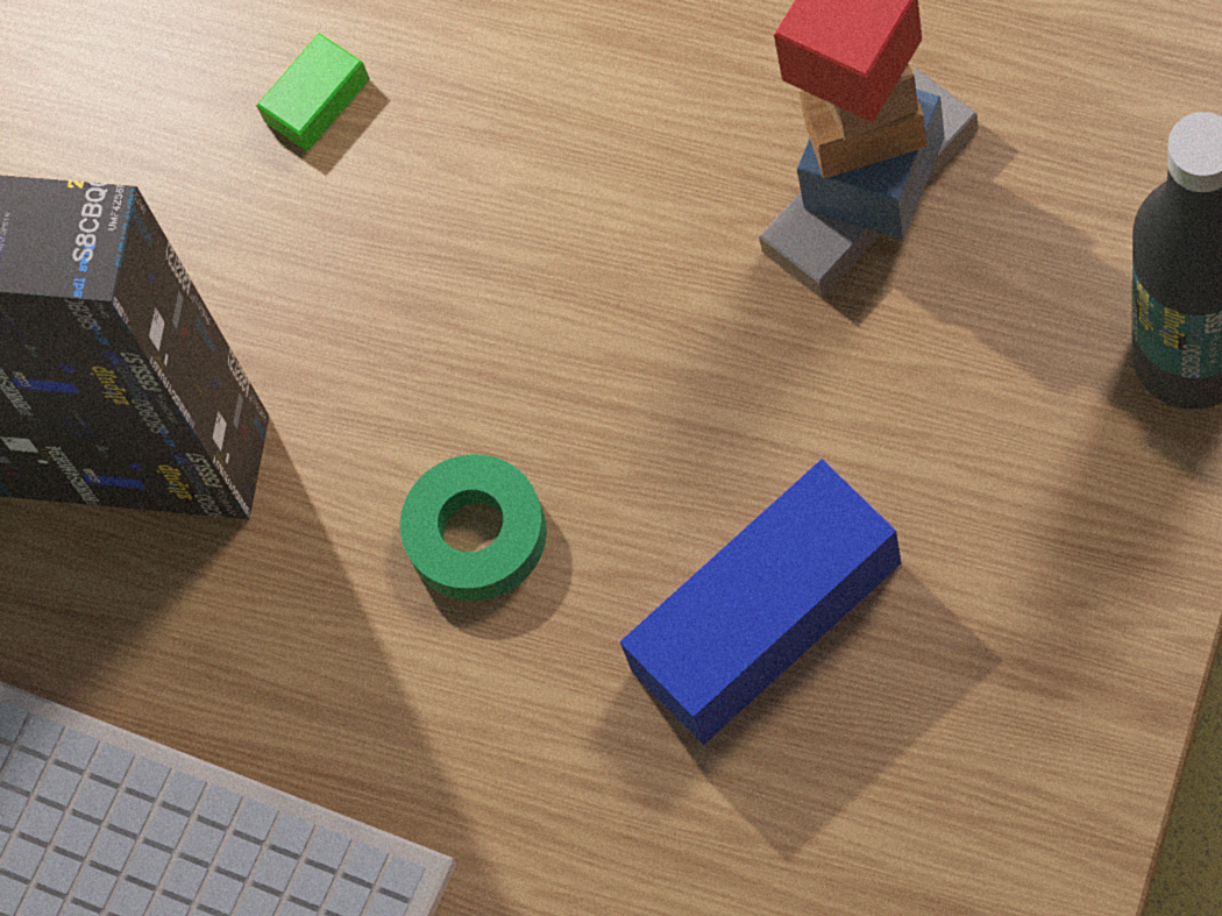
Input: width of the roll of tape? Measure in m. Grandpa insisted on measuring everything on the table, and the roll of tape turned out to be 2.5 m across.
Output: It looks closer to 0.07 m, so I'd double-check that 2.5 m.
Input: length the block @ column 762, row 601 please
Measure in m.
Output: 0.13 m.
